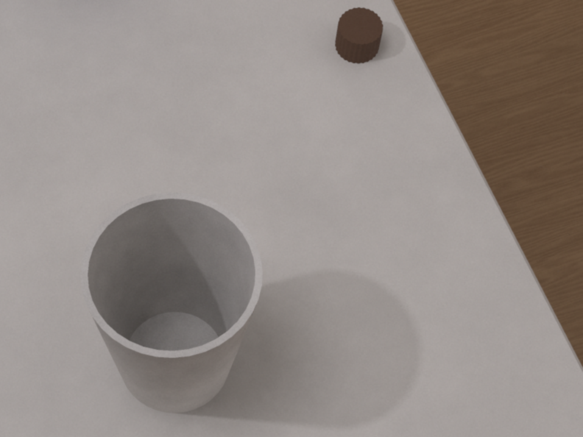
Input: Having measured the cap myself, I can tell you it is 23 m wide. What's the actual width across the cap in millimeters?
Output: That 23 m doesn't fit this picture. I'd estimate 23 millimetres.
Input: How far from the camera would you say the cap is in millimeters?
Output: approximately 725 millimetres
